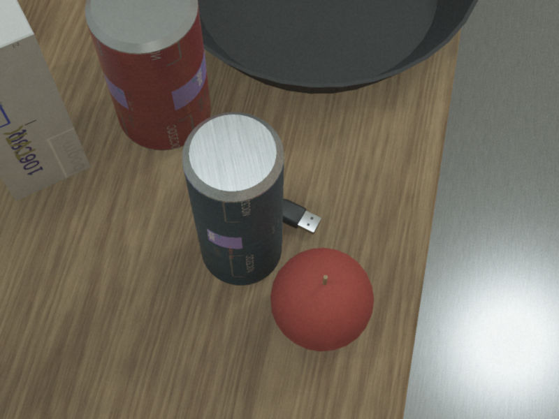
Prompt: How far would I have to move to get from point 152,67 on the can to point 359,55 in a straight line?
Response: 0.185 m

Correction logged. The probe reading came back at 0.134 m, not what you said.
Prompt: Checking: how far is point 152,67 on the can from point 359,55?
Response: 0.134 m

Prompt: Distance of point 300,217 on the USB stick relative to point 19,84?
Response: 0.142 m

